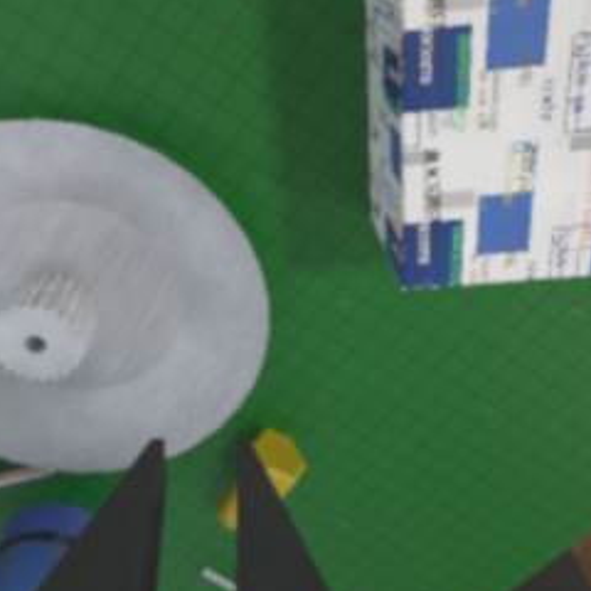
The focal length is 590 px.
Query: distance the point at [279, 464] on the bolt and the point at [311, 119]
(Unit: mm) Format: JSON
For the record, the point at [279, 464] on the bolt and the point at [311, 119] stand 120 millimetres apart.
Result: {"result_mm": 120}
